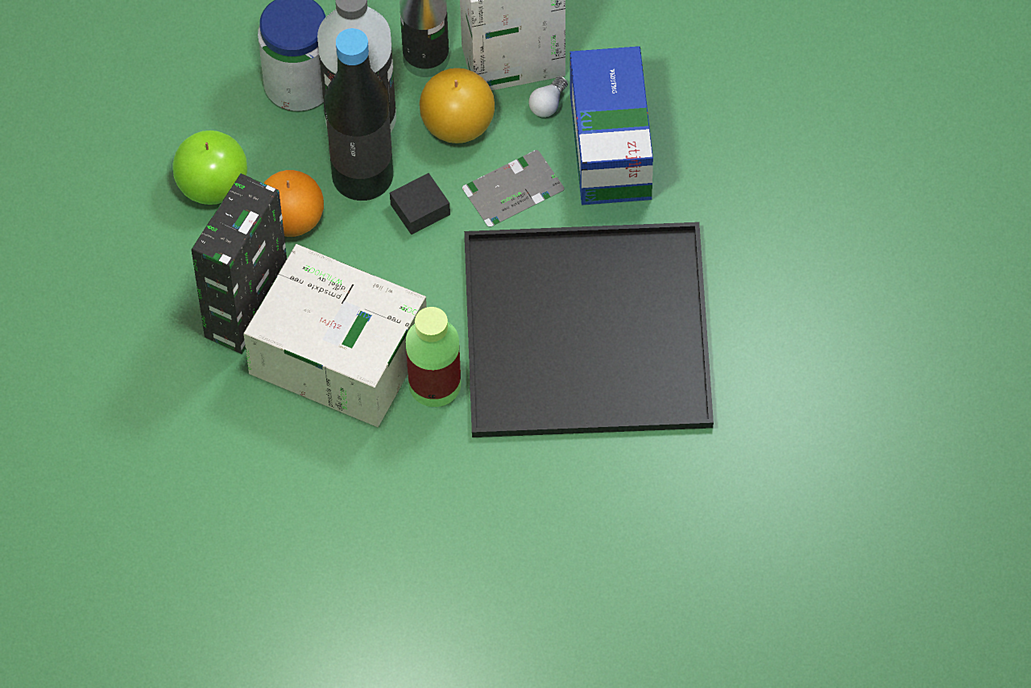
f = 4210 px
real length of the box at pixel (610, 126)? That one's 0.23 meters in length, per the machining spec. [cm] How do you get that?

Real span = 23.0 cm (your figure)
No estimate is needed, so the answer is 23.0 cm.
